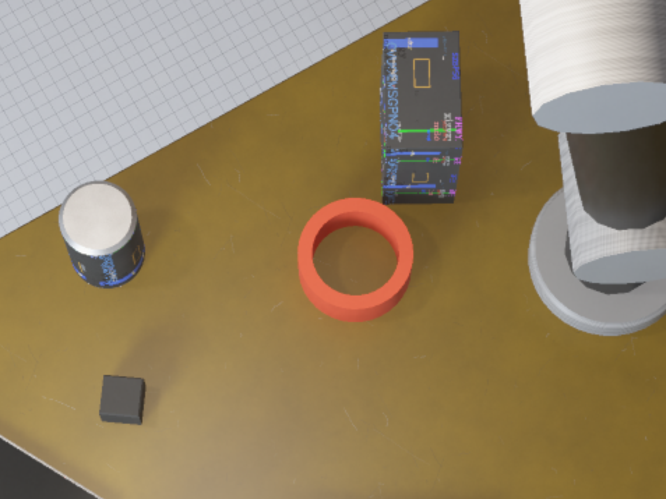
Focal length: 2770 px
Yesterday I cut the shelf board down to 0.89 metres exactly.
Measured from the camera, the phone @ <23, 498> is 2.39 metres away.
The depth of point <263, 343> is 2.43 metres.
